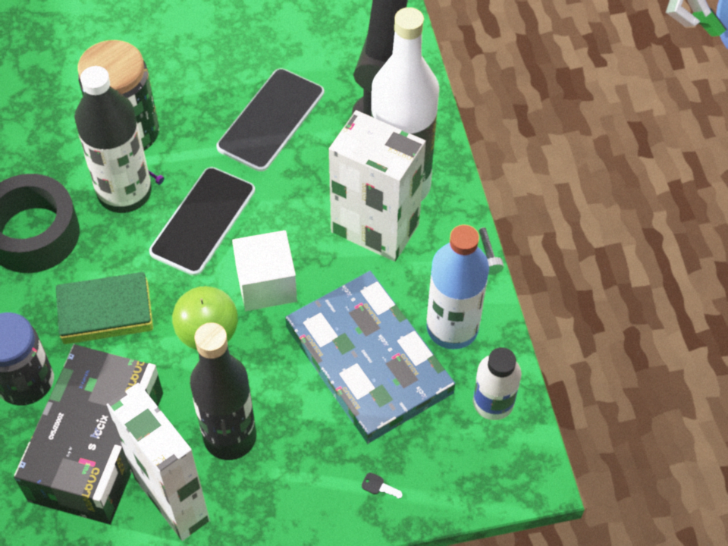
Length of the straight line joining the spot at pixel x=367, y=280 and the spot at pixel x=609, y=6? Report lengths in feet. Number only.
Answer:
5.5
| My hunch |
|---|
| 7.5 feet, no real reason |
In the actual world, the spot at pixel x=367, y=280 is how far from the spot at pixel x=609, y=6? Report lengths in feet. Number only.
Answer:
5.5
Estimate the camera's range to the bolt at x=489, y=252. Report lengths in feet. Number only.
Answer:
5.1
